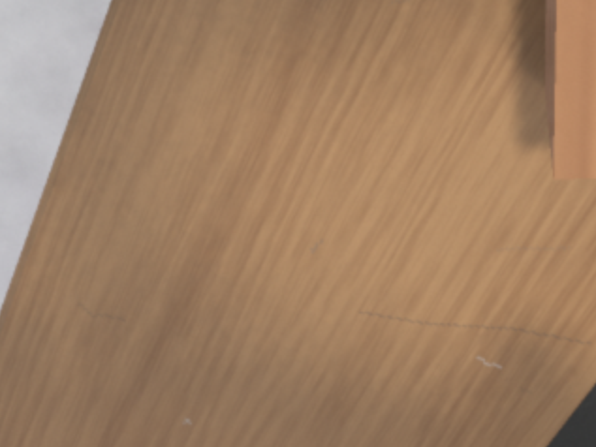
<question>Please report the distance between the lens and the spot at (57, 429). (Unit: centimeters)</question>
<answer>28.2 cm</answer>
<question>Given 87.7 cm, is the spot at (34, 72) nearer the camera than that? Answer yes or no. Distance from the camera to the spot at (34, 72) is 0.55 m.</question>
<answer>yes</answer>
